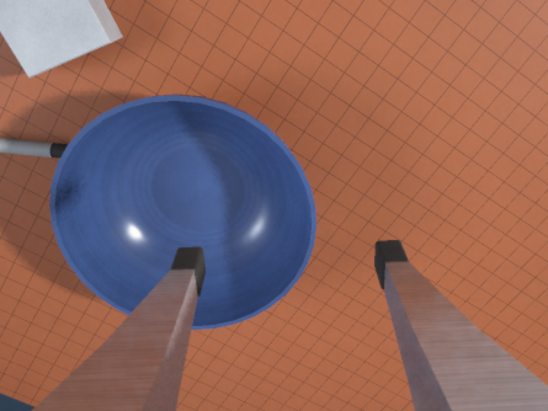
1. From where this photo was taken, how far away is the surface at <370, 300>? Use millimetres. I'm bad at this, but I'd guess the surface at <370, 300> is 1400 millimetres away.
397 millimetres
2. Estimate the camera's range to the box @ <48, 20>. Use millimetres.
287 millimetres
